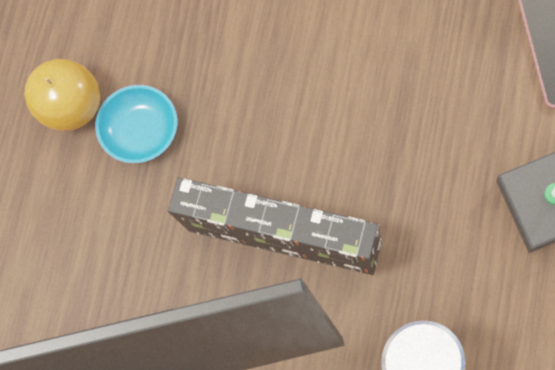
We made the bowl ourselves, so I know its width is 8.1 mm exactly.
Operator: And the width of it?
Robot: 8.1 mm can't be right. It looks like about 8.1 centimeters.
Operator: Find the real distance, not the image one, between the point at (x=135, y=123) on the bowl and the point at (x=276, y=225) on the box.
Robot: 22.5 centimeters.
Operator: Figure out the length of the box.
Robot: 20.1 centimeters.
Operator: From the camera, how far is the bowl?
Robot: 98.1 centimeters.
